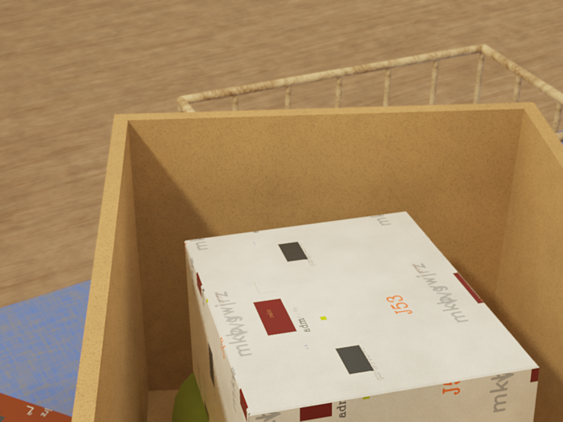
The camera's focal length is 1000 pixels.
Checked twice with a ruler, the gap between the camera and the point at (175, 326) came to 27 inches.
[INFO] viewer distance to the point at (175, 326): 27 inches
